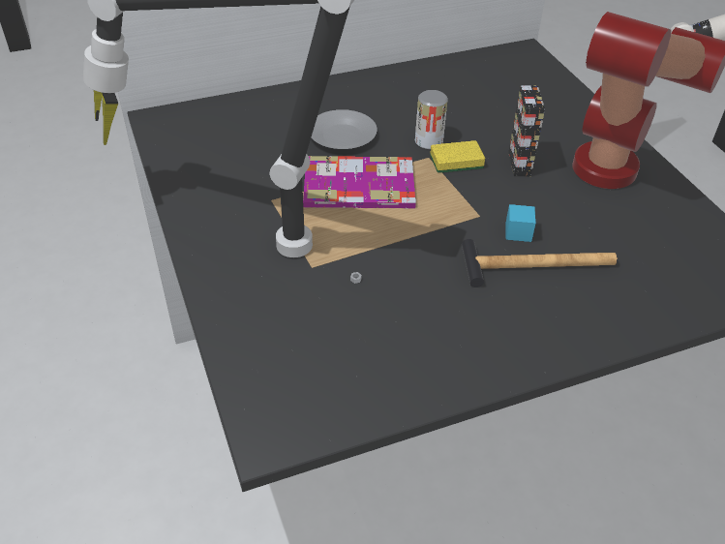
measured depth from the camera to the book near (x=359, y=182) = 170cm
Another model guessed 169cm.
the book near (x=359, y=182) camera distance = 170cm
